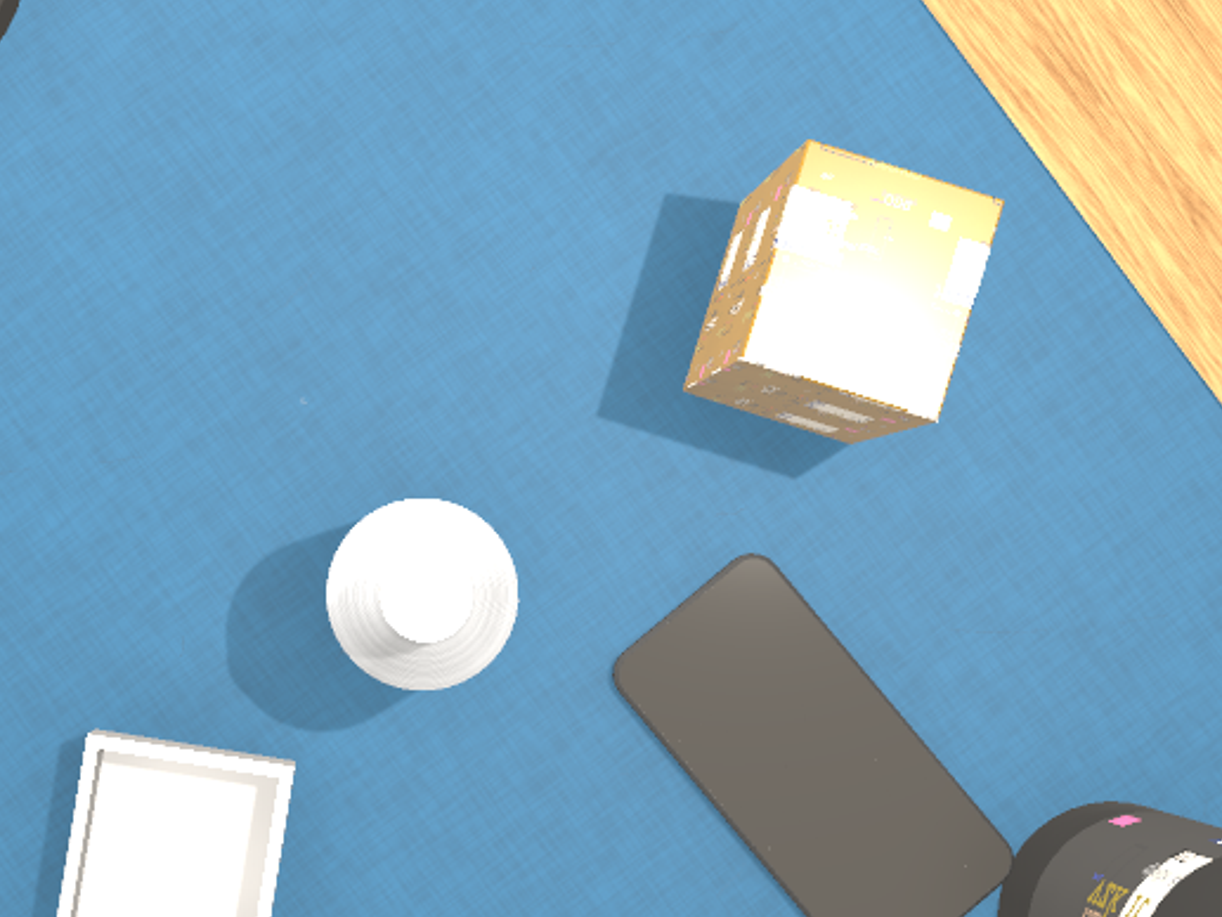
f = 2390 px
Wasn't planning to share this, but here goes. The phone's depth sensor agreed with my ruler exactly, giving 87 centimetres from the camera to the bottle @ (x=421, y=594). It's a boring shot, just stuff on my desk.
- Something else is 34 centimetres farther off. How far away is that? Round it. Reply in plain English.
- That would be 121 centimetres.
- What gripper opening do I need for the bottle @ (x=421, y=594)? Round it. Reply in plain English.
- 7 centimetres
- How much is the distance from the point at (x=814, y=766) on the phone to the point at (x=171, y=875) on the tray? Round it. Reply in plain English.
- Straight line: 28 centimetres.
